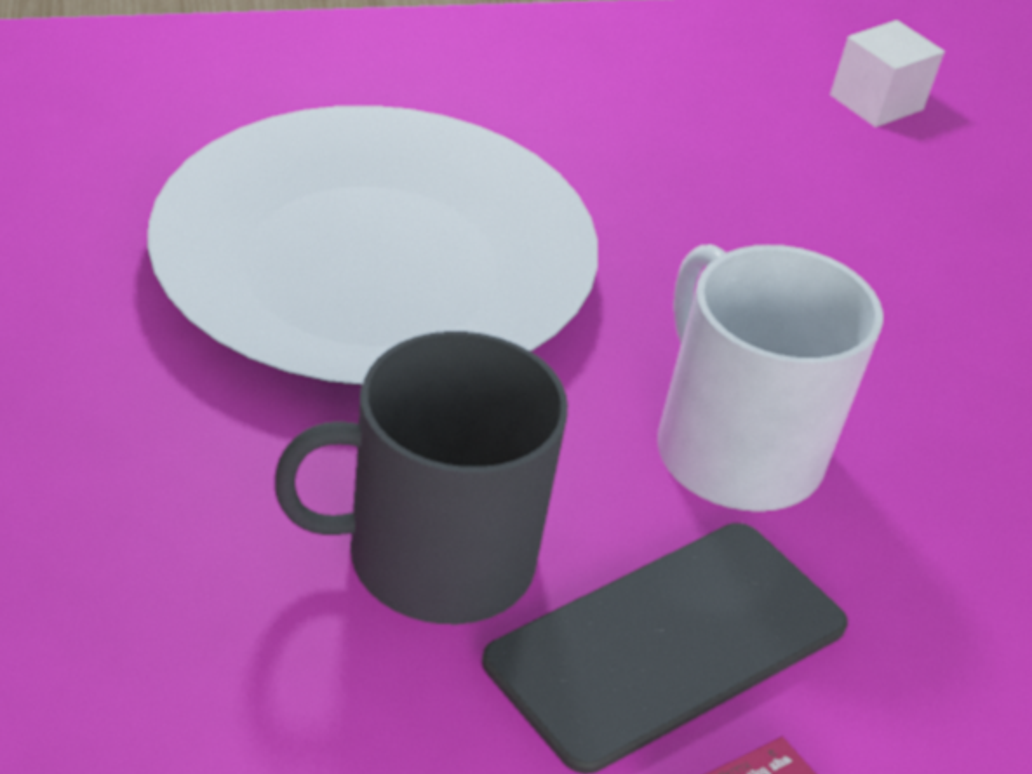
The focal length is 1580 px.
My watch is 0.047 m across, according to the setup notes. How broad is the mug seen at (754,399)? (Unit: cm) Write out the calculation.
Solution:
Depth ≈ 73.2 cm
Edge pixels: (676, 367), (856, 388)
Size in the image = √((856 − 676)² + (388 − 367)²) = 181 px
Real size = depth × size in the image ÷ focal length = 73.2 × 181 ÷ 1580 = 8.4 cm
